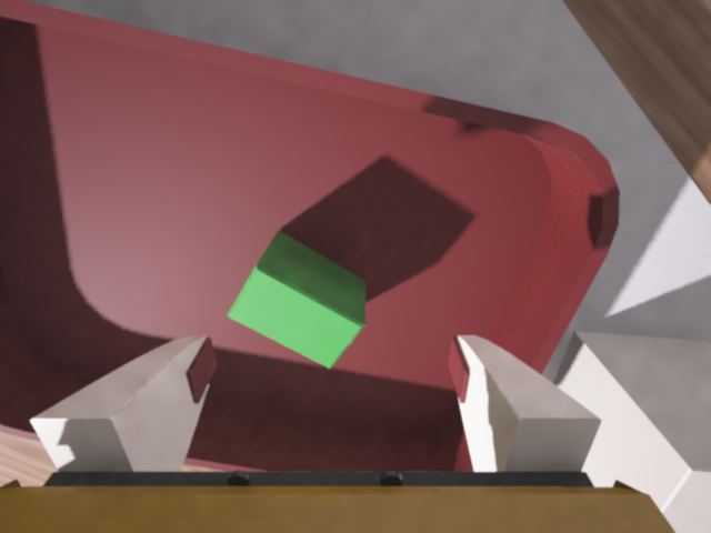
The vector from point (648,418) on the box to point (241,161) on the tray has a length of 8.9 inches.
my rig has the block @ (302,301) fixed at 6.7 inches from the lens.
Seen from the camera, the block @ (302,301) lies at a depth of 6.7 inches.
